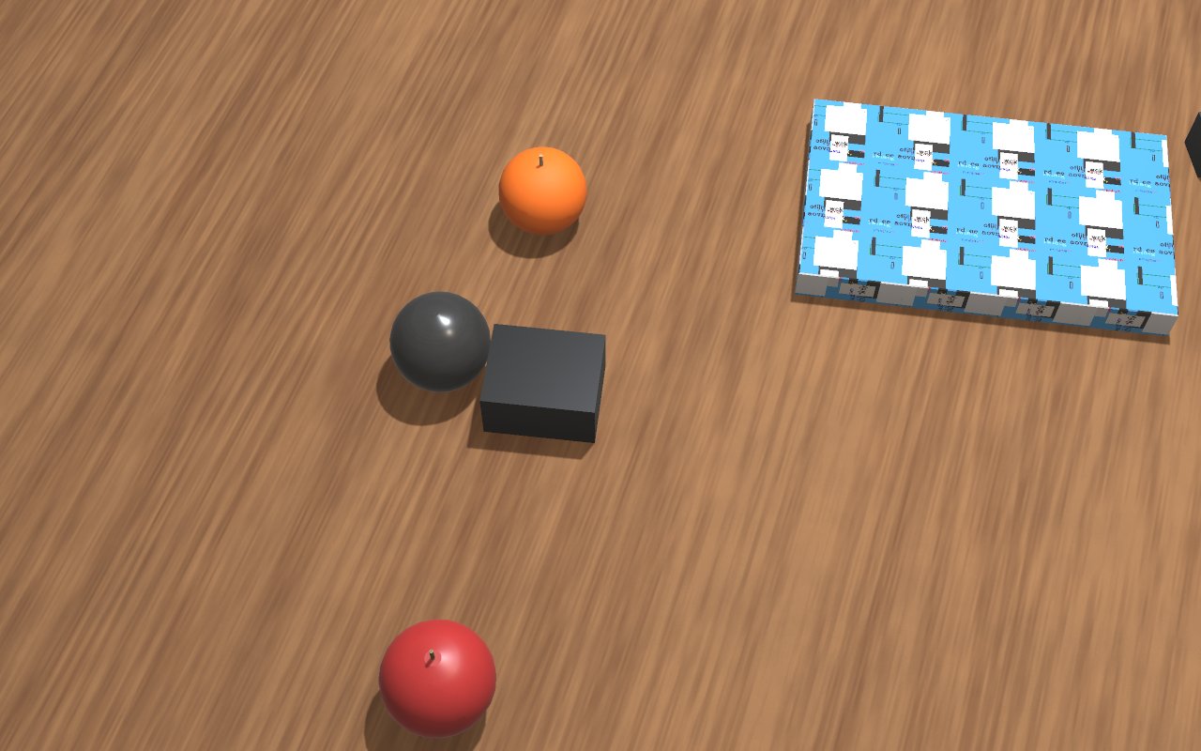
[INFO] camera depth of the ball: 101 cm.
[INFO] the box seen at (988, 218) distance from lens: 111 cm.
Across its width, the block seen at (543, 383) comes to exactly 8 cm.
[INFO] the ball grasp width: 7 cm.
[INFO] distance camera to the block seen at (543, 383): 107 cm.
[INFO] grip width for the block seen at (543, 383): 8 cm.
